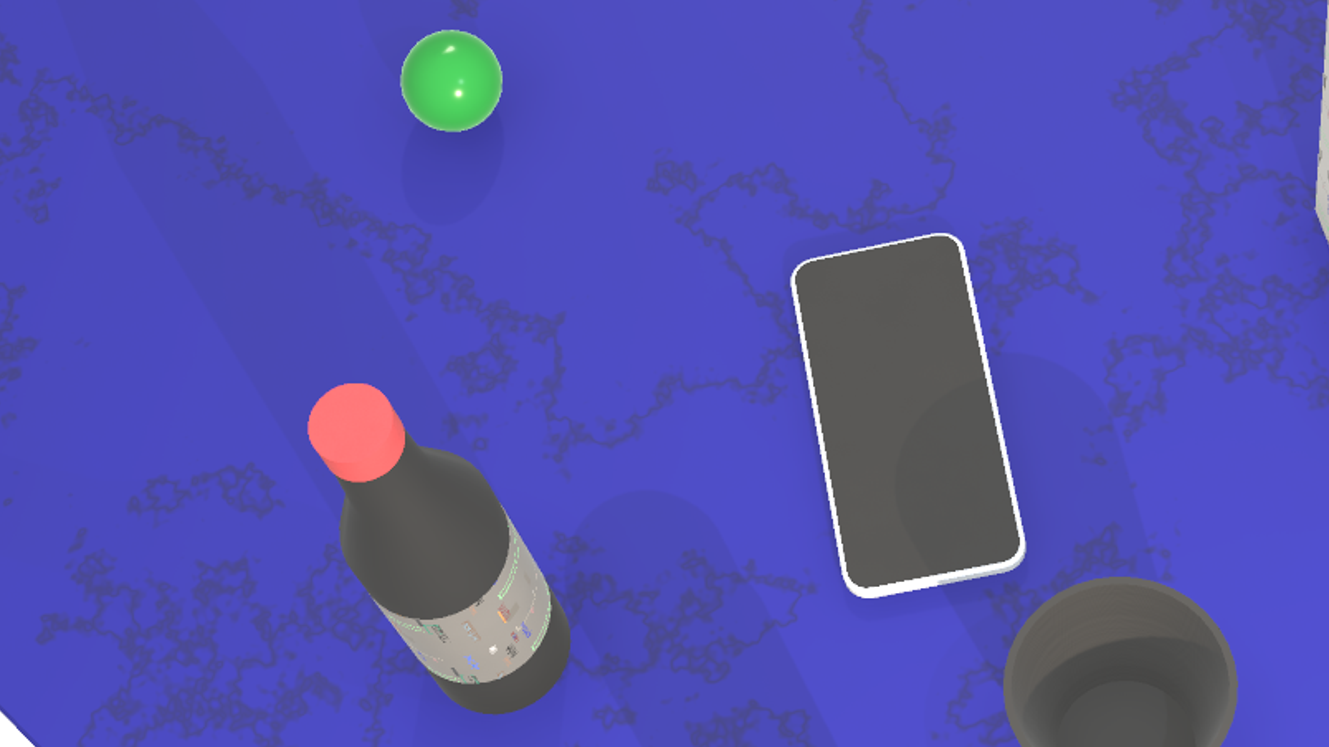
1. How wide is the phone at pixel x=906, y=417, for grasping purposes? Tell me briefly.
Just about 74 mm.
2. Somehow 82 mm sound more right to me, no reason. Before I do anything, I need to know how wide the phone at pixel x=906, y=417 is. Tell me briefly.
Roughly 74 mm.
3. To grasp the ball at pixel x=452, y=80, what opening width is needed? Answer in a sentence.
My estimate is 44 mm.
